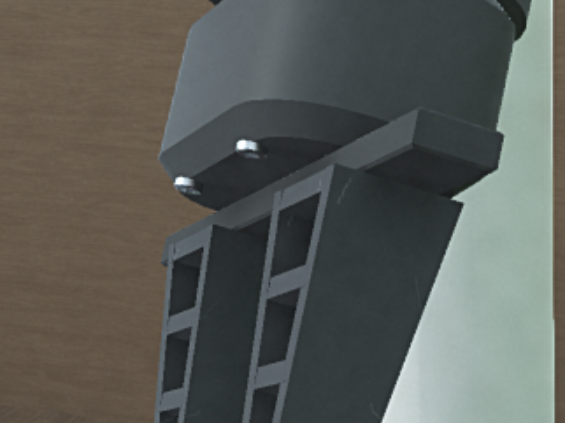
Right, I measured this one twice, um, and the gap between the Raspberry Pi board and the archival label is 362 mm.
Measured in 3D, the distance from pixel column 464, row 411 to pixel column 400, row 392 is 19 mm.
